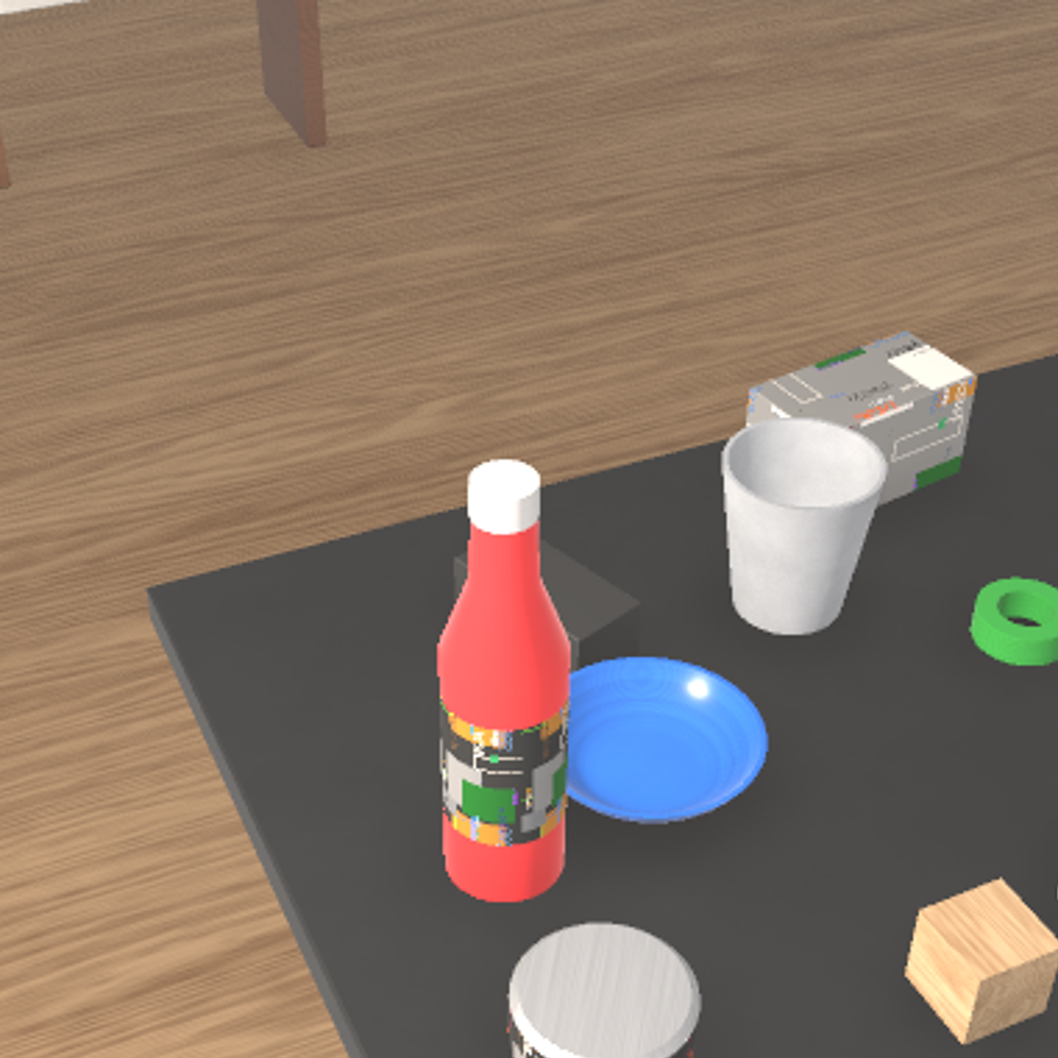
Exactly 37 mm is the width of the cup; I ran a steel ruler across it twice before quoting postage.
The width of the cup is 37 mm.
